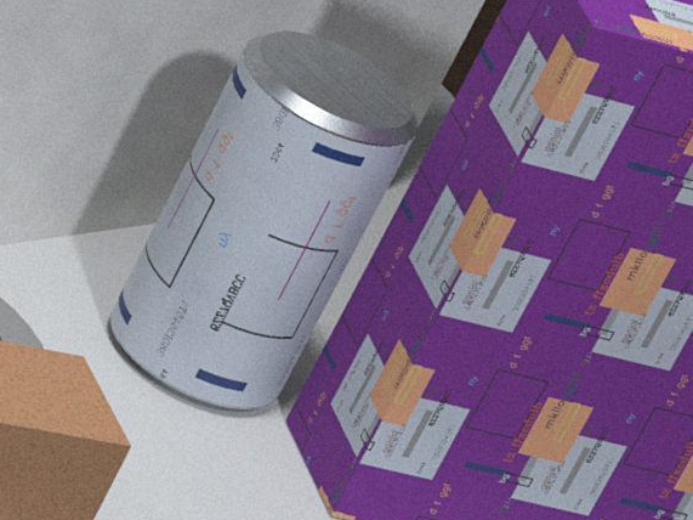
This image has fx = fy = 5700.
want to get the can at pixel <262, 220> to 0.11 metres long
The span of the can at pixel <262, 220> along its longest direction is 0.13 metres.
